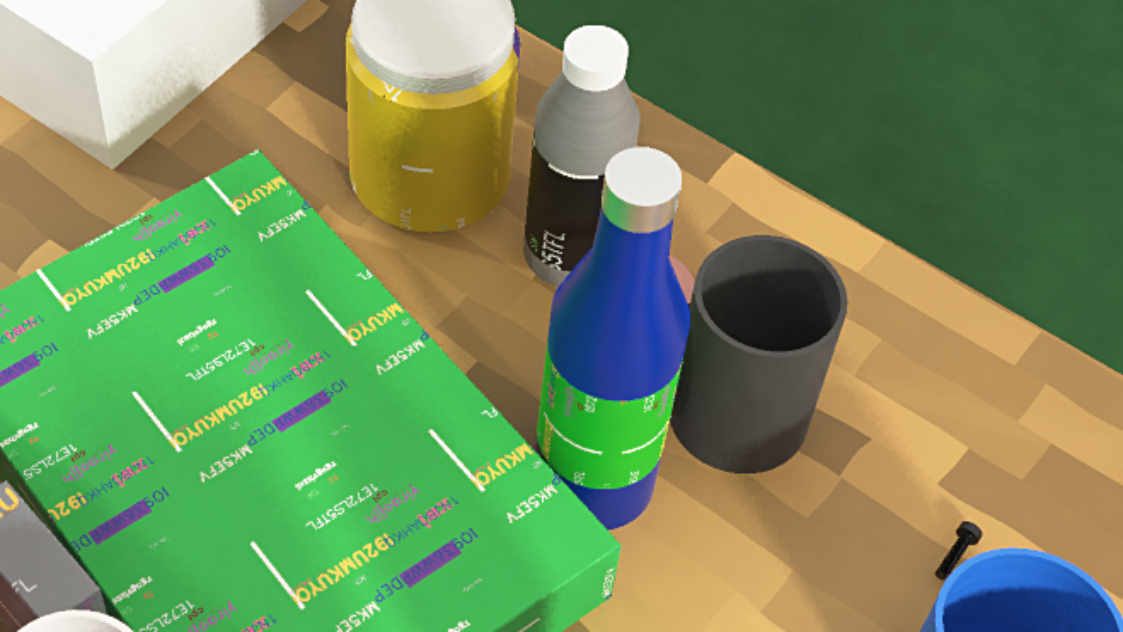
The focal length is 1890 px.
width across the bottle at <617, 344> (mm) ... 58
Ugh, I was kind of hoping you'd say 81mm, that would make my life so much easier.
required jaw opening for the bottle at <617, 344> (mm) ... 58
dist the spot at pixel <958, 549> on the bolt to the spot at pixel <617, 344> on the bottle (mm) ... 225
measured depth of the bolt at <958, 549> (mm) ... 895
